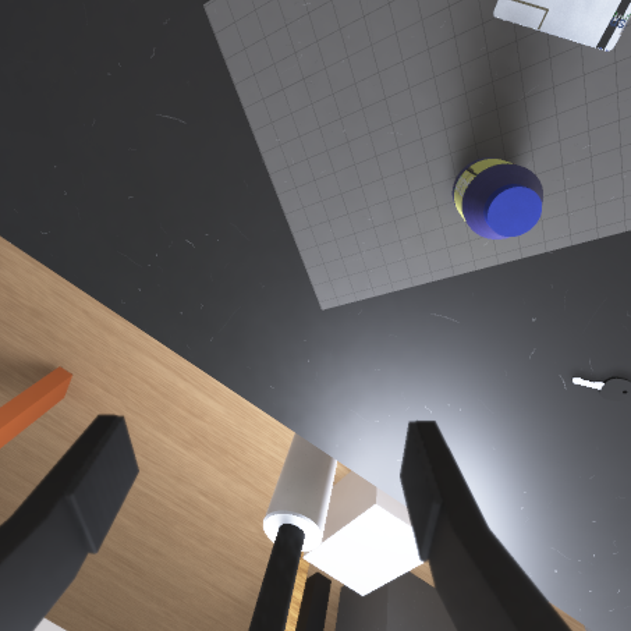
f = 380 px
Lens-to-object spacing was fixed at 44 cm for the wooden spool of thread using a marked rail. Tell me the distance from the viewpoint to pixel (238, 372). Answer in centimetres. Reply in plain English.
In camera coordinates, pixel (238, 372) has a depth of 46.4 cm.
